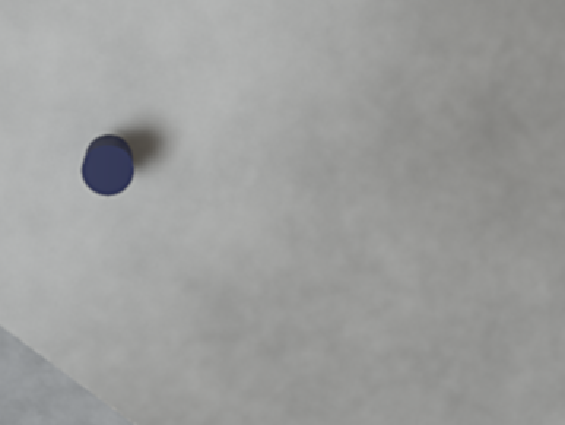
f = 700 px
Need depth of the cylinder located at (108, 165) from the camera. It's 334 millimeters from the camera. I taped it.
334 millimeters
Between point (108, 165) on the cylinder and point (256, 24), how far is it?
111 millimeters
